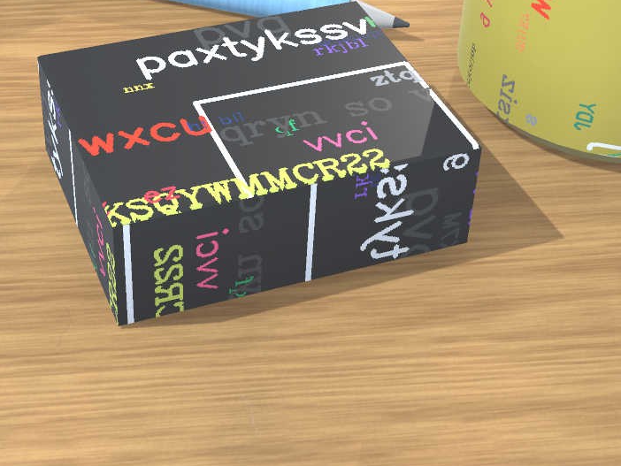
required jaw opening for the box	9.2 cm
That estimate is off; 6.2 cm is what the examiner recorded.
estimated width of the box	6.2 cm
